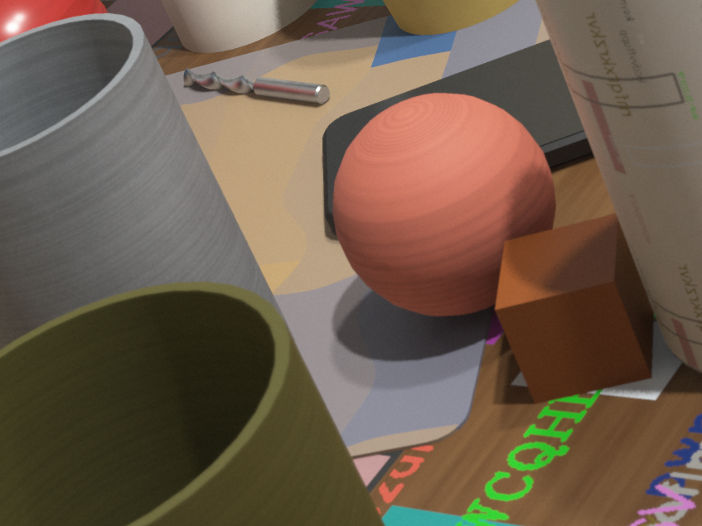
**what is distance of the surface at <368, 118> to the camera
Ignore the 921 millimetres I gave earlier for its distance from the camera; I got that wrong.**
Approx. 665 millimetres

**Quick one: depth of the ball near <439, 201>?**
Approx. 526 millimetres

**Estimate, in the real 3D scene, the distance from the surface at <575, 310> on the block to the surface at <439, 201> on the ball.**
Approx. 48 millimetres

